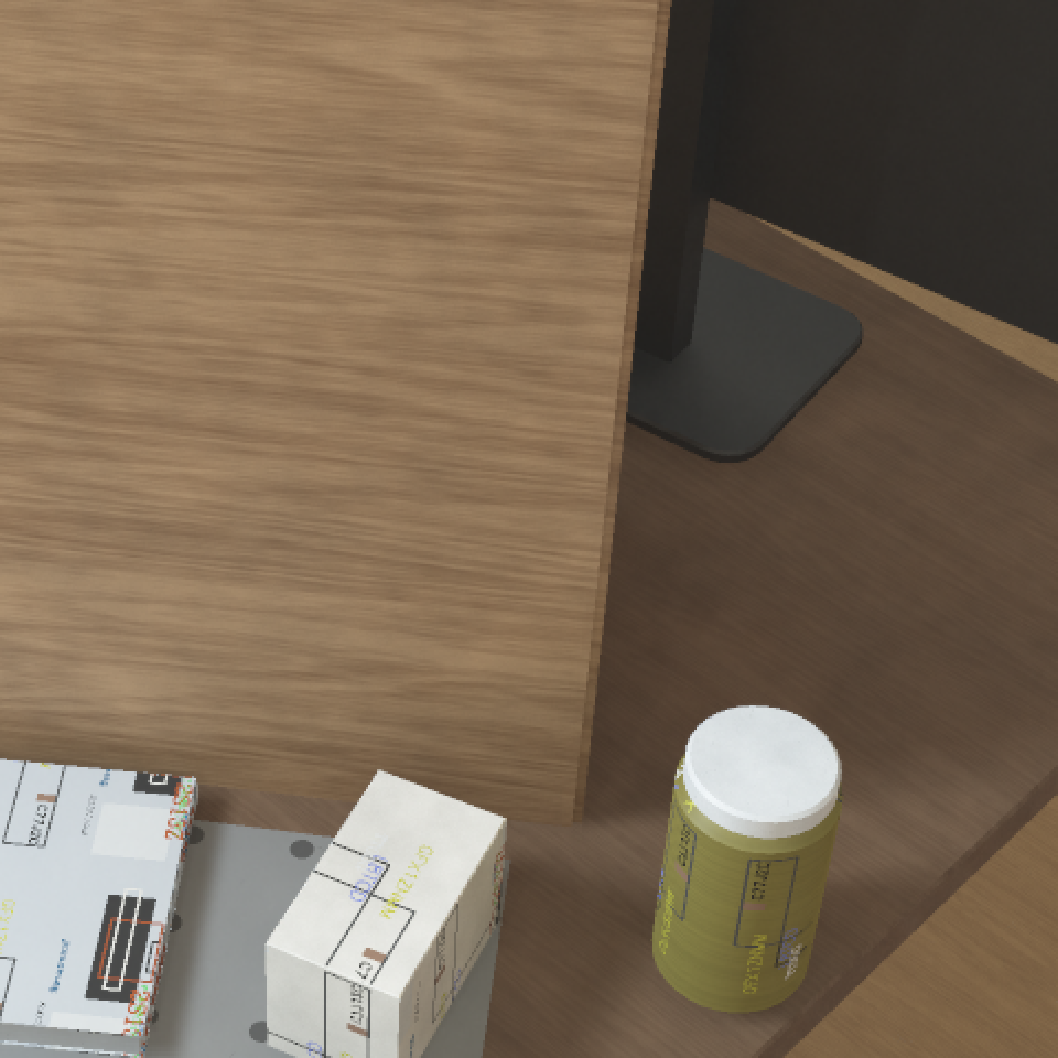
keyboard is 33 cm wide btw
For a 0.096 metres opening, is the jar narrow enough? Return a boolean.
true

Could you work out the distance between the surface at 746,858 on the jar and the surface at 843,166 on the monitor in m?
0.47 metres

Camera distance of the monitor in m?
1.477 metres

